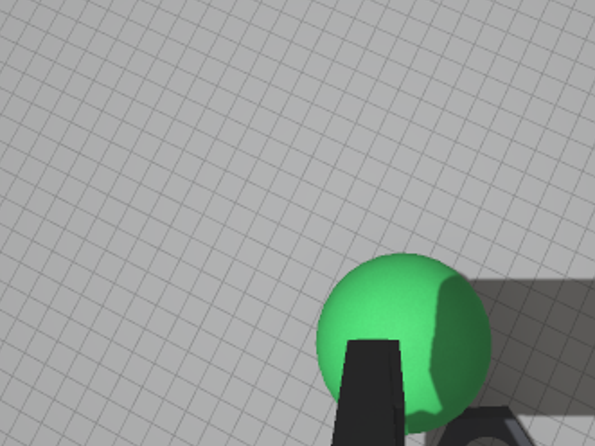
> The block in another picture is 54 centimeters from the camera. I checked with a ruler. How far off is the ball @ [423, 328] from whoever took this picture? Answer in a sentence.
The distance from the camera to the ball @ [423, 328] is 21.3 centimeters.
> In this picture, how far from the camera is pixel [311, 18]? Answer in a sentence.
Pixel [311, 18] sits 29.7 centimeters from the camera.
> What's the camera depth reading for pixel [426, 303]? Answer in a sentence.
Pixel [426, 303] is at a depth of 21.7 centimeters.
